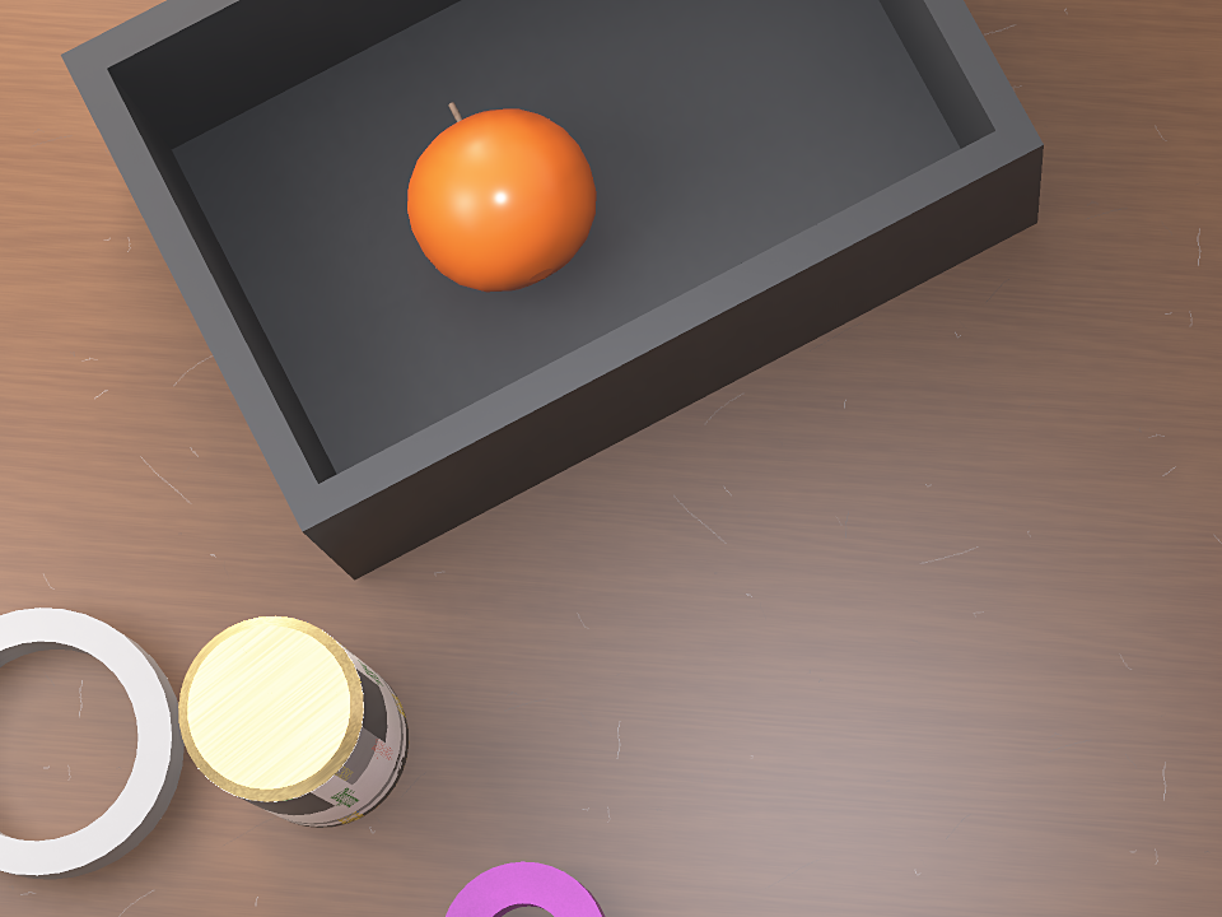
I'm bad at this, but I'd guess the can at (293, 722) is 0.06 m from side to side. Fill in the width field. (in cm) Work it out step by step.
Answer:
Depth ≈ 136.2 cm
Edge pixels: (253, 804), (335, 640)
Size in pixels = √((335 - 253)² + (804 - 640)²) = 183 px
Focal length ≈ 3850 px
Real size = depth · size in pixels / focal length = 136.2 · 183 / 3850 = 6.5 cm
